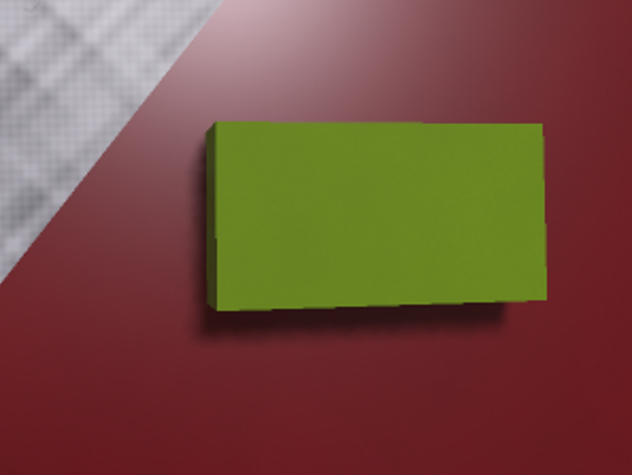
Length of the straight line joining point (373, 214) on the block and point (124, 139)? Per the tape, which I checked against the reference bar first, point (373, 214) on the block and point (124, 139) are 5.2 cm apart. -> No need to estimate: it's 5.2 cm.
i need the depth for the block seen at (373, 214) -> The camera is 20.3 cm from the block seen at (373, 214).
